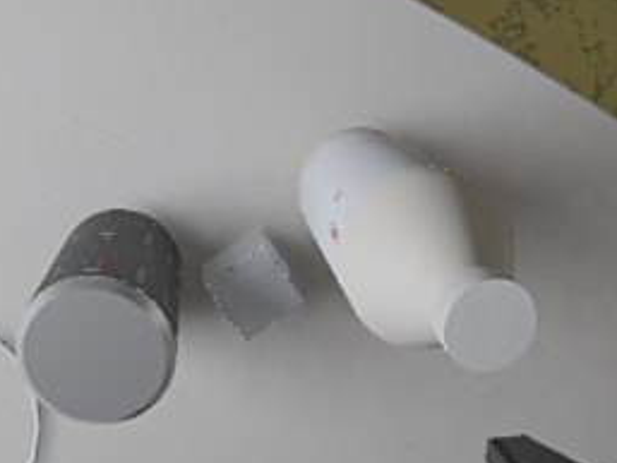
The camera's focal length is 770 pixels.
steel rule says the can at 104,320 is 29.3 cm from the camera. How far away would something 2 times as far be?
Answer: Going by the figure you gave, it's 58.6 cm.
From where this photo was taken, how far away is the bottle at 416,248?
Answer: Depth: 25.8 cm.
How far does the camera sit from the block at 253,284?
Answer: 38.8 cm.
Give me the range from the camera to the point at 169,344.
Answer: 30.1 cm from the camera.
